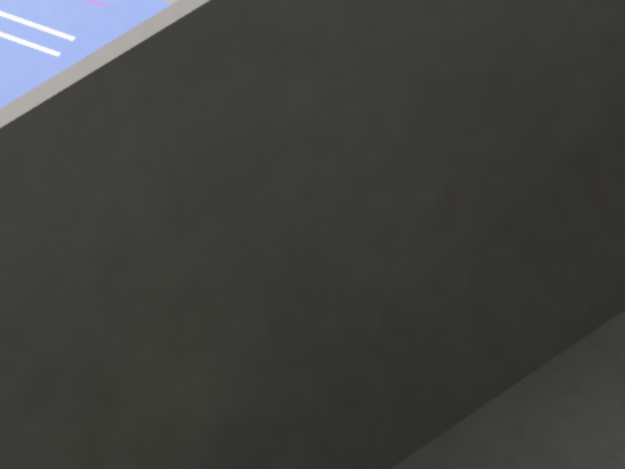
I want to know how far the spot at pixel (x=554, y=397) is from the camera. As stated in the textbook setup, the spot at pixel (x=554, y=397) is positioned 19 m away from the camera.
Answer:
It looks closer to 1.4 m, so I'd double-check that 19 m.
